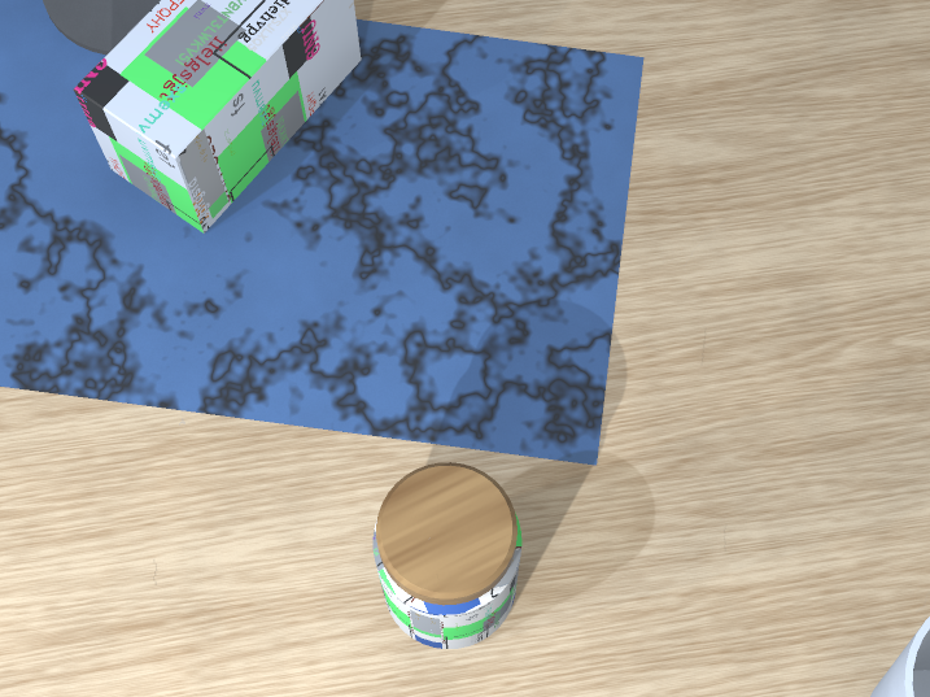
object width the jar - 2.2 inches
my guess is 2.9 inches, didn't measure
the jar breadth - 2.2 inches
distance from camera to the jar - 21.5 inches
